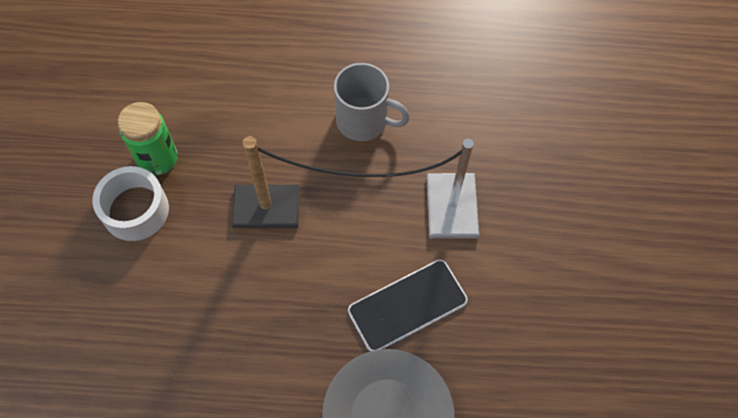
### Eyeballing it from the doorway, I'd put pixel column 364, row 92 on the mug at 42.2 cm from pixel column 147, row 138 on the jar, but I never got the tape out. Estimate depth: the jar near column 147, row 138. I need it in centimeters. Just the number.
106.3

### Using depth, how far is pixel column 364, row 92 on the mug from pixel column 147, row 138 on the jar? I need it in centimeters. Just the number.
33.5

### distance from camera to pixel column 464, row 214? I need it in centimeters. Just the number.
112.1

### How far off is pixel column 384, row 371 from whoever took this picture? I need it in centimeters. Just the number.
103.2

